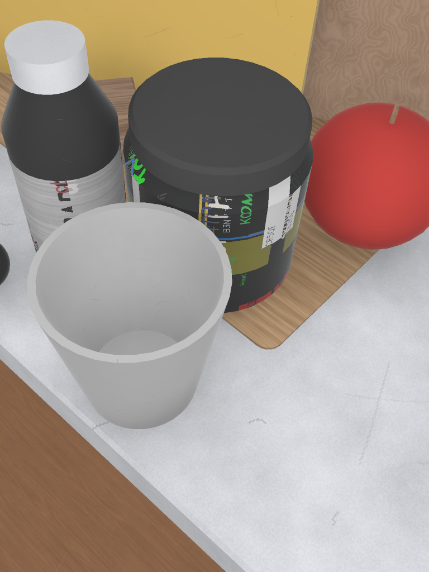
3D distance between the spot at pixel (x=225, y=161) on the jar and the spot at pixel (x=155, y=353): 0.08 meters
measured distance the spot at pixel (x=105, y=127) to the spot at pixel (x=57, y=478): 1.03 meters
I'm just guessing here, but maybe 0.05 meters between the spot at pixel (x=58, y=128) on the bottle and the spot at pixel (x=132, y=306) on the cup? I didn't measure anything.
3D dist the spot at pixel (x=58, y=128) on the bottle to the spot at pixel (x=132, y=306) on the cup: 0.09 meters
